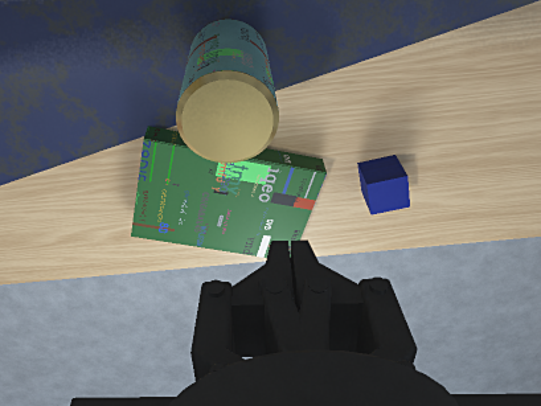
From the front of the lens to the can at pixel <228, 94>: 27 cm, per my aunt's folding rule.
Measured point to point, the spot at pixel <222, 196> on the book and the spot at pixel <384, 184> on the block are 15.2 cm apart.
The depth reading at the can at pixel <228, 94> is 27 cm.
